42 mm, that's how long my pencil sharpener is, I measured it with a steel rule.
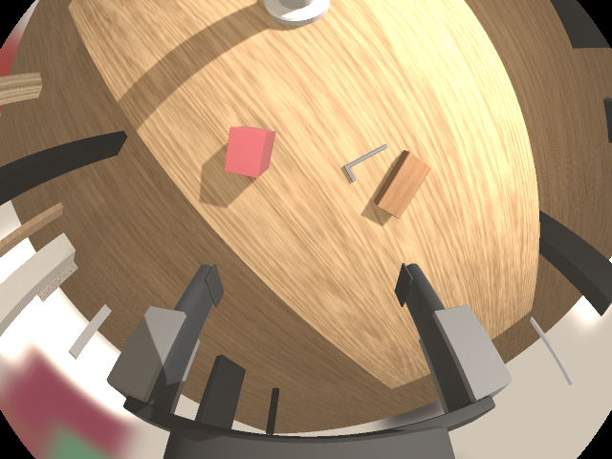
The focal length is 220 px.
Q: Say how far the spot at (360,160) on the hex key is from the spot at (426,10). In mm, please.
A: 279
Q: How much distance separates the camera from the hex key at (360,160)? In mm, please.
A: 293
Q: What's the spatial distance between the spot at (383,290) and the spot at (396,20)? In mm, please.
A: 467
